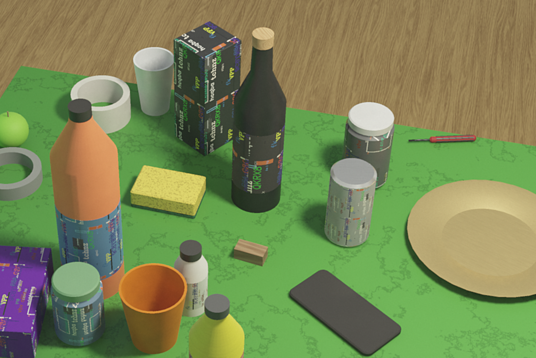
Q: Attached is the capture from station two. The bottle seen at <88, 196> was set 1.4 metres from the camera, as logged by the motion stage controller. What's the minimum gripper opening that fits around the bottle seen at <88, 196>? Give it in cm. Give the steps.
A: Distance from the camera = 140.0 cm (as stated)
Endpoints: (54, 201), (119, 197)
Span in the image = √((119 - 54)² + (201 - 197)²) = 65 px
Focal length ≈ 1150 px
True span = distance from the camera · span in the image / focal length = 140.0 · 65 / 1150 = 7.9 cm
